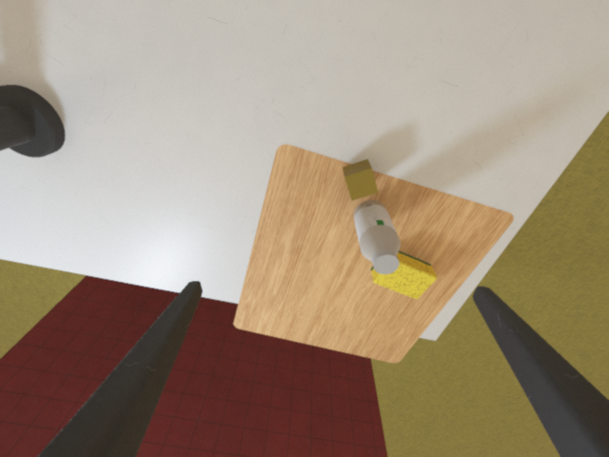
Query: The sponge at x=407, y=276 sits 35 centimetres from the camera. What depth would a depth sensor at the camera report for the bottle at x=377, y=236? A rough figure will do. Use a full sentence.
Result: The bottle at x=377, y=236 is at a depth of 27 centimetres.
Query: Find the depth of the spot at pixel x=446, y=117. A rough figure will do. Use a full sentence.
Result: The camera depth at the spot at pixel x=446, y=117 is 28 centimetres.
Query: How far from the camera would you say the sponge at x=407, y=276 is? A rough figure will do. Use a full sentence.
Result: The camera depth at the sponge at x=407, y=276 is 35 centimetres.
